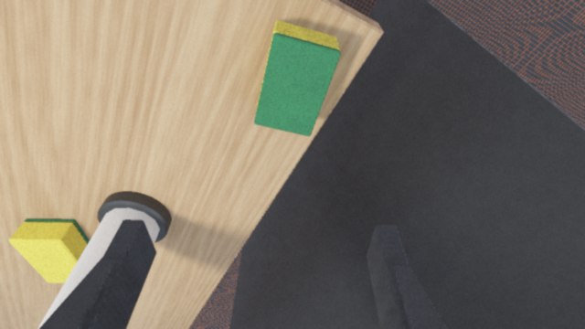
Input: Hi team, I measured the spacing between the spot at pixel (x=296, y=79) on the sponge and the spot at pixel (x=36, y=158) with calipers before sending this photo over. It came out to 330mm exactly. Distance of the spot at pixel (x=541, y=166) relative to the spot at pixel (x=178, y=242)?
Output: I get 495mm.
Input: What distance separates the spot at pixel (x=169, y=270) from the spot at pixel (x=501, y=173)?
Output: Straight line: 523mm.
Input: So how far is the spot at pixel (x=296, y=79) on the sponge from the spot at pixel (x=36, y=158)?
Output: It comes to 330mm.
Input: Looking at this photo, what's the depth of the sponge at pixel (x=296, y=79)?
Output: 265mm.
